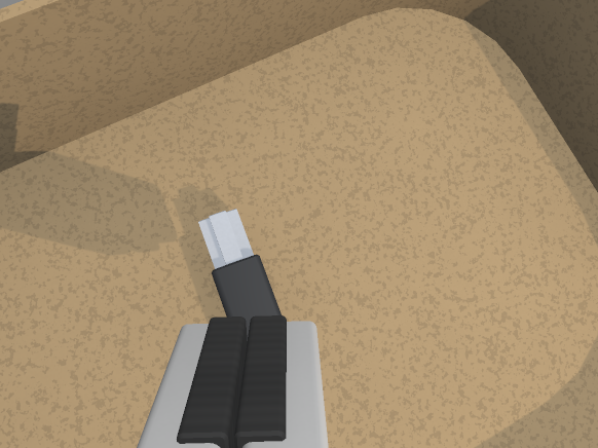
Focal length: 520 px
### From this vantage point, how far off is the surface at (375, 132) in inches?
6.7

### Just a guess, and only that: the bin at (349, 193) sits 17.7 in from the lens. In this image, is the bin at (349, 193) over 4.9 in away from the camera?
yep

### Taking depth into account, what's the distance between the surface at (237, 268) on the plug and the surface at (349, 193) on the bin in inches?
1.8

